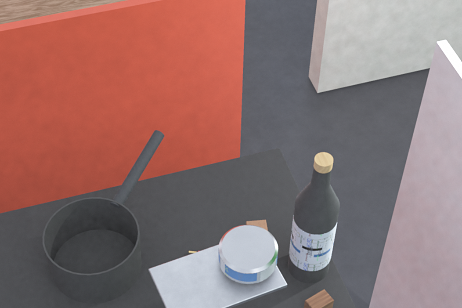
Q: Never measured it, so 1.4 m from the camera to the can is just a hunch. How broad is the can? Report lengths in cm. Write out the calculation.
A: Depth: about 126.8 cm
Endpoints: (218, 254), (277, 254)
Size in the image = 277 - 218 = 59 px
Focal length: about 890 px
Real size = depth * size in the image / focal length = 126.8 * 59 / 890 = 8.4 cm
